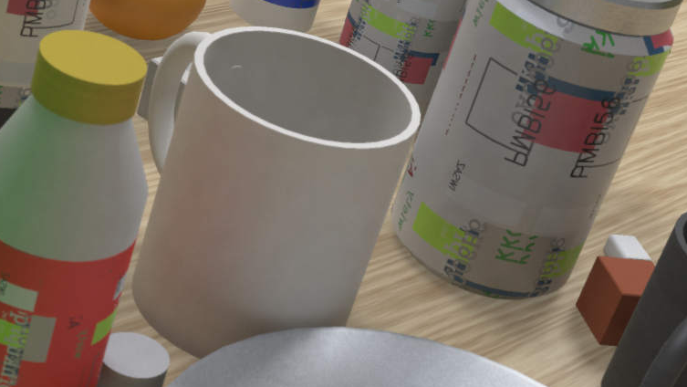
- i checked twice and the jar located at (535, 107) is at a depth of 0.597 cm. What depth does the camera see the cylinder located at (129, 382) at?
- 0.5 m.
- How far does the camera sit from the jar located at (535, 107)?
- About 0.597 m, going by the photo. Is 0.597 cm a typo?
